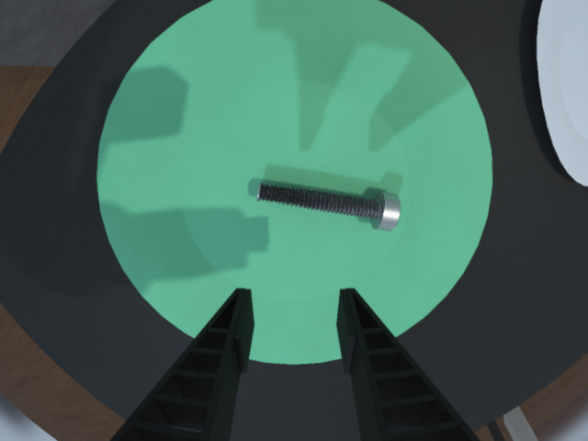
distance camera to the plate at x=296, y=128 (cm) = 16
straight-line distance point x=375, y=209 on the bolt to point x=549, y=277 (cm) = 23
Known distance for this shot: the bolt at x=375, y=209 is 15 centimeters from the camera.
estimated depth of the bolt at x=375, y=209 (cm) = 15
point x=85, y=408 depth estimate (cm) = 154
